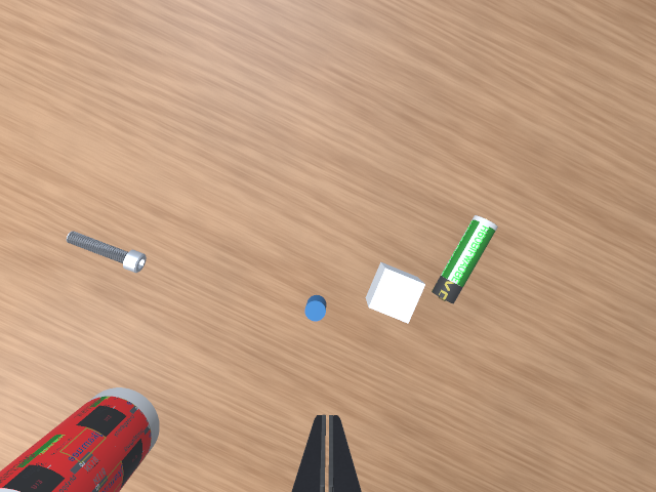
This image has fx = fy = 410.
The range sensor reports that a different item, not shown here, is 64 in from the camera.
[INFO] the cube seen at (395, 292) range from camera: 11.3 in.
